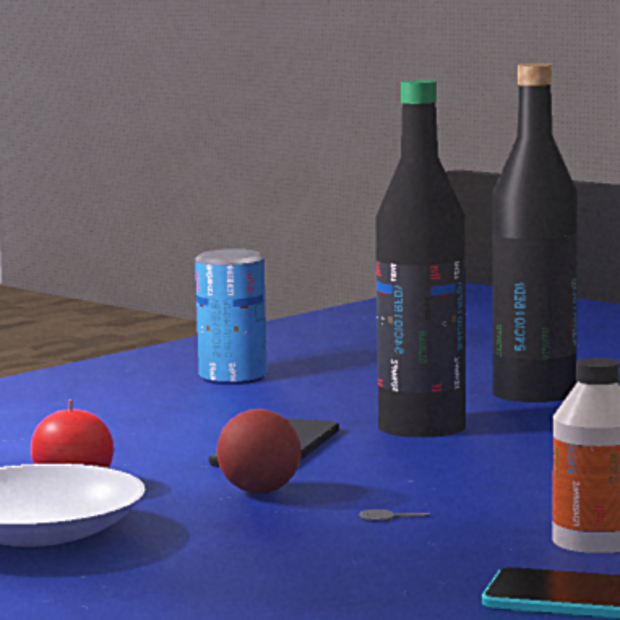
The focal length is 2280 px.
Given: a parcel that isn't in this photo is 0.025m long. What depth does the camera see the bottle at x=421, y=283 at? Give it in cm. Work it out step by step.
Real size ≈ 30.4 cm
Endpoints: (420, 80), (420, 437)
Apparent size = 437 - 80 = 357 px
Depth = focal length · real size / apparent size = 2280 · 30.4 / 357 = 194.2 cm
